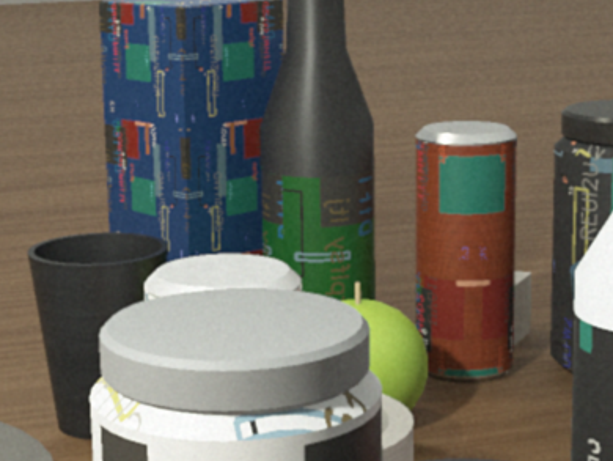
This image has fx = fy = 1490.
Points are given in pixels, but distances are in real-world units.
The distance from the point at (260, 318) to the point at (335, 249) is 345 millimeters.
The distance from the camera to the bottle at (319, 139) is 755 millimeters.
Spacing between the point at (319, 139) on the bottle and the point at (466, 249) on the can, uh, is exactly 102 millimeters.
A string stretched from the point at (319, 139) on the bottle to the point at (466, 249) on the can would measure 102 millimeters.
